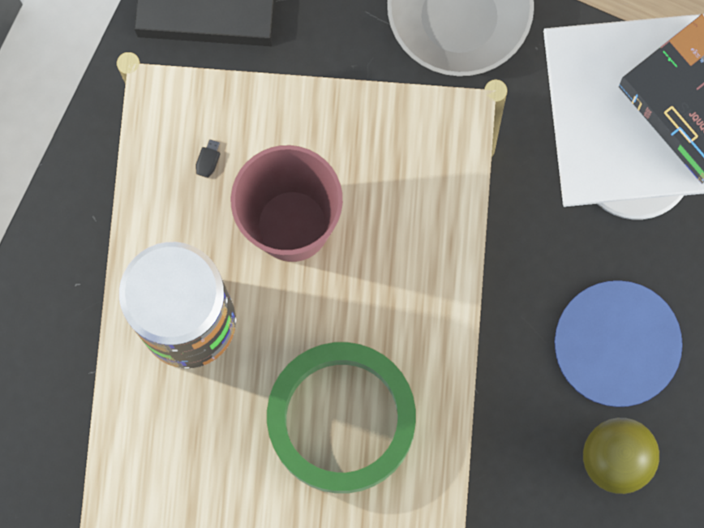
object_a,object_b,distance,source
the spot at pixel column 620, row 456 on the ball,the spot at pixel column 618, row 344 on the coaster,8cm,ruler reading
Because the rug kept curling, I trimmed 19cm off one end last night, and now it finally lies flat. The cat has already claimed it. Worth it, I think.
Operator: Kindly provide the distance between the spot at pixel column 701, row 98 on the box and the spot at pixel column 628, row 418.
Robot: Approx. 20cm.
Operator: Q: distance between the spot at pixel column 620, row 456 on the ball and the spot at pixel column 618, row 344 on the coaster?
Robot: 8cm.
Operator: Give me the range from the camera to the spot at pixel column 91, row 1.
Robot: Approx. 201cm.
